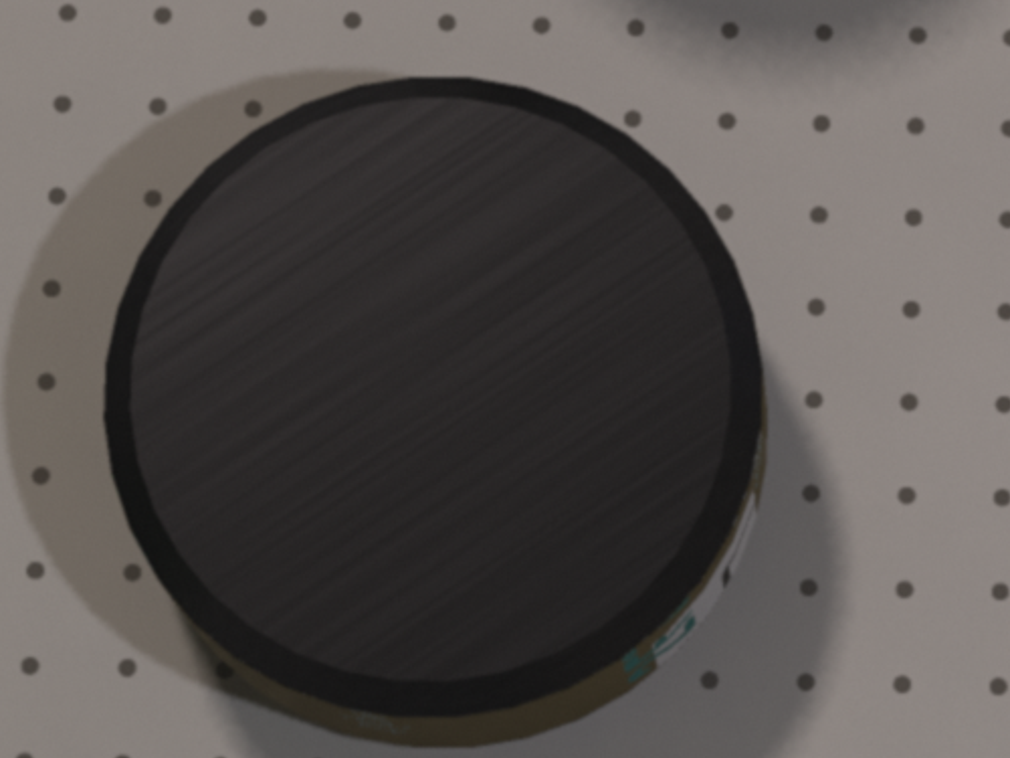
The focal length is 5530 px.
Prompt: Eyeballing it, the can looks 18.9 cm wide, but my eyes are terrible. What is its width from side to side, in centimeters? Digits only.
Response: 8.5

